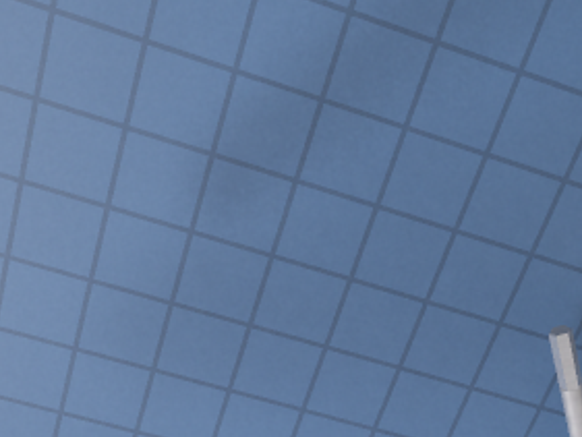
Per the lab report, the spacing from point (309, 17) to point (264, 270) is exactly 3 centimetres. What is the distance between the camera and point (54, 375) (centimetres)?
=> 12
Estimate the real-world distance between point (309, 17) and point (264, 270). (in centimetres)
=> 3
